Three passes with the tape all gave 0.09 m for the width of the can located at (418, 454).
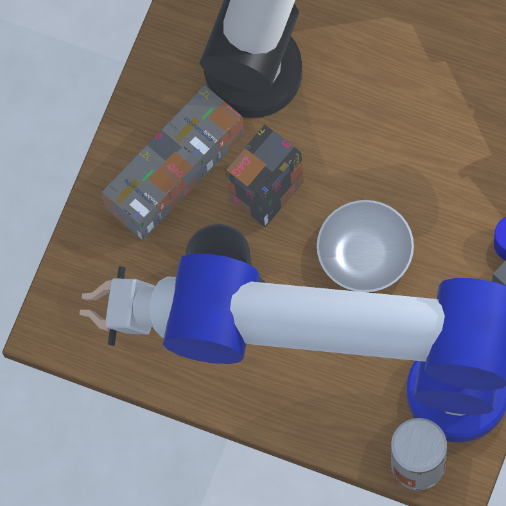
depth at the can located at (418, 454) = 4.99 m
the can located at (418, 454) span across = 0.09 m
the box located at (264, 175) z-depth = 5.13 m
